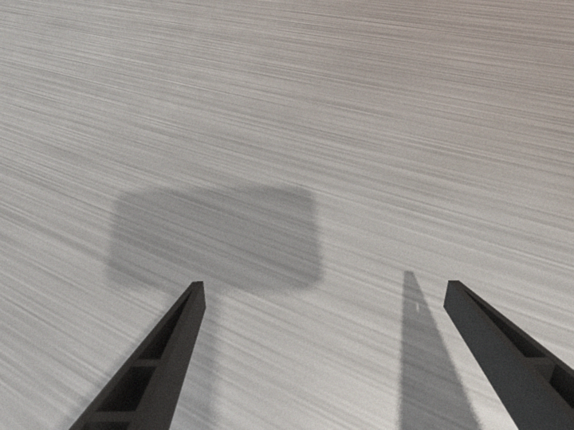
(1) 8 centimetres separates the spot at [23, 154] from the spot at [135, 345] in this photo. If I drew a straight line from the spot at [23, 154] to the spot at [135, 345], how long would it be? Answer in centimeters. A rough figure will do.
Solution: 8 centimetres
